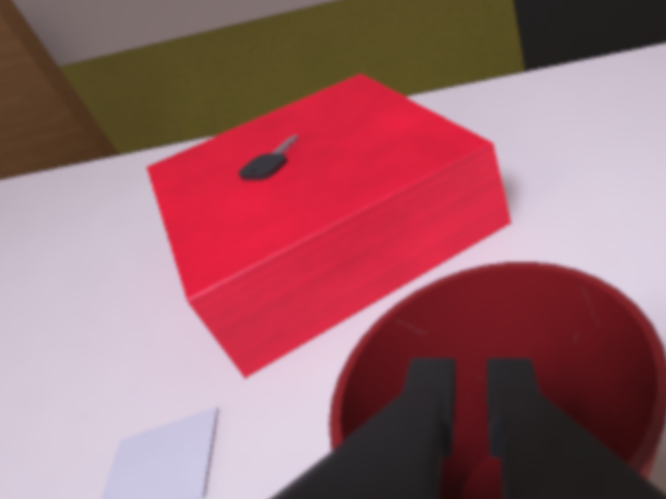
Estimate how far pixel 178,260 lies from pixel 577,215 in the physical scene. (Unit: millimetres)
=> About 207 millimeters.
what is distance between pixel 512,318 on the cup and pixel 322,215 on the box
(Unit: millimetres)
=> About 128 millimeters.
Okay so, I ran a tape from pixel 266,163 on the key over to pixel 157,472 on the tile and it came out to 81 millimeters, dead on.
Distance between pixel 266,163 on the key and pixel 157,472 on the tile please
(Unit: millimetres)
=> 81 millimeters.
